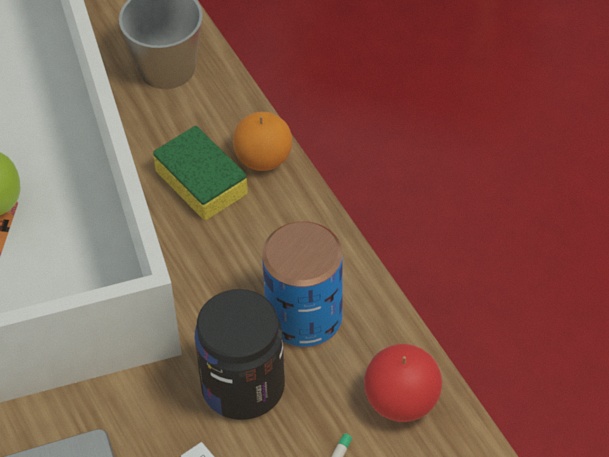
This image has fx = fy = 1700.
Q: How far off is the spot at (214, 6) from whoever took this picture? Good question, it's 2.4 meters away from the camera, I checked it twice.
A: 2.4 meters
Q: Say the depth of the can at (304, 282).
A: about 1.21 meters
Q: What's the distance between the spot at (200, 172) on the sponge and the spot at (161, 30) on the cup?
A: about 0.16 meters
